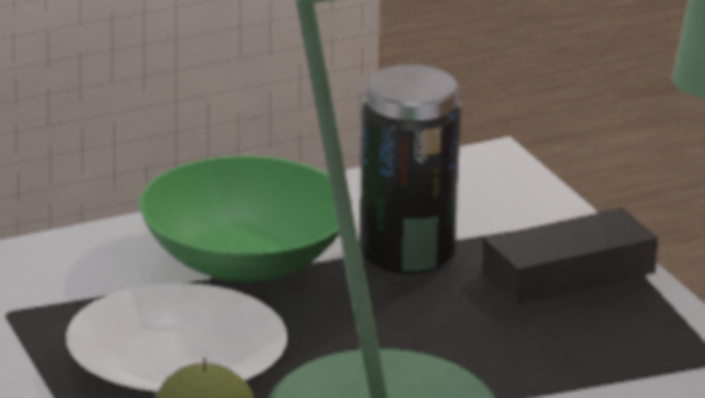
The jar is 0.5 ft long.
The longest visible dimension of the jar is 0.5 ft.
